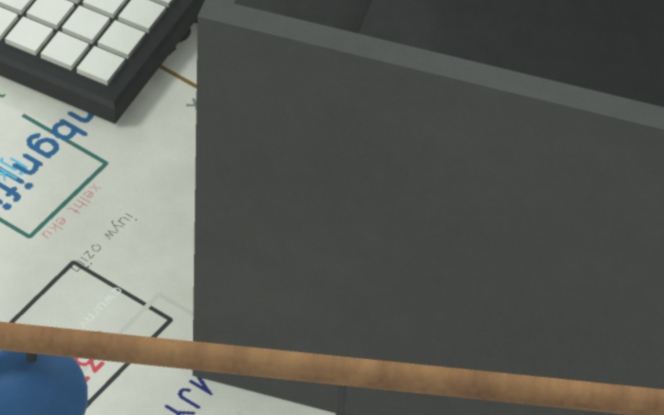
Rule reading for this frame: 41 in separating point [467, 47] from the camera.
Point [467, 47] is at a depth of 41 in.
